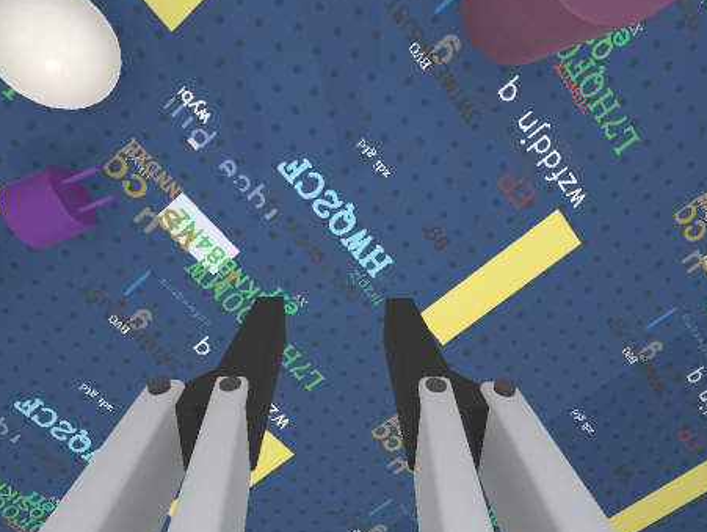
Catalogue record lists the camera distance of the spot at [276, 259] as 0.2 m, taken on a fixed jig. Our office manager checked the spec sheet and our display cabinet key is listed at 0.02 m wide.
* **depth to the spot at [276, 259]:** 0.2 m.
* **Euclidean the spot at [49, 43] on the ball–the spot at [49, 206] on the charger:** 0.06 m.
